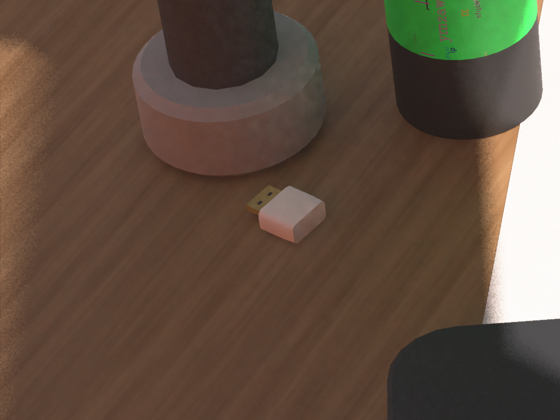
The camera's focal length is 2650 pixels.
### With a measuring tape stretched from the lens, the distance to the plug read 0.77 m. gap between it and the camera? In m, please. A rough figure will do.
0.77

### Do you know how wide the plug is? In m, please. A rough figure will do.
0.02

